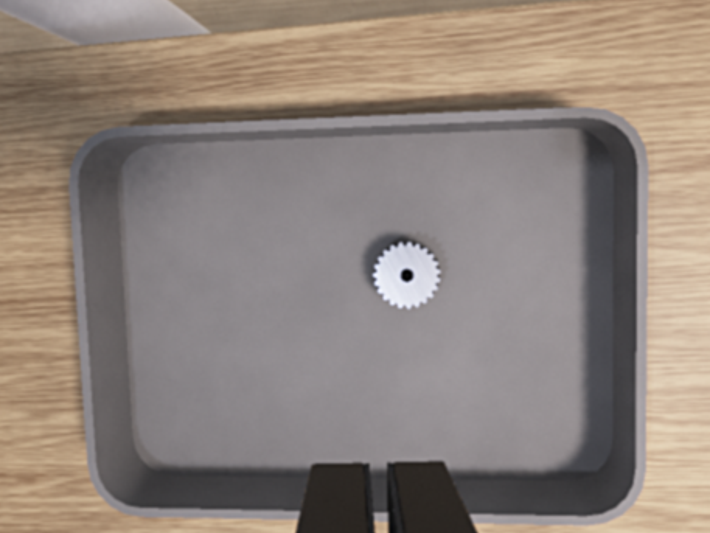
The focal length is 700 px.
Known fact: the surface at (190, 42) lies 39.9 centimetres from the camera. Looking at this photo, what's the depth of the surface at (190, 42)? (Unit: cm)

It's 39.9 centimetres.

